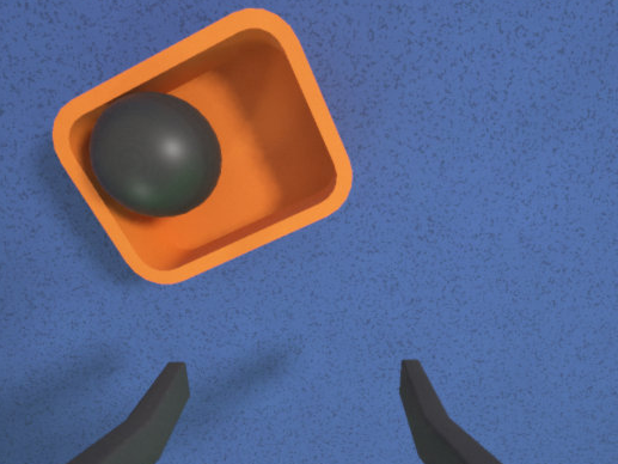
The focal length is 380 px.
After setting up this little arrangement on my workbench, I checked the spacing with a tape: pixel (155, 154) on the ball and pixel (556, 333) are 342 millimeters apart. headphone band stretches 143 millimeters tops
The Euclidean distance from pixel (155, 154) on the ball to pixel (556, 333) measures 342 millimeters.
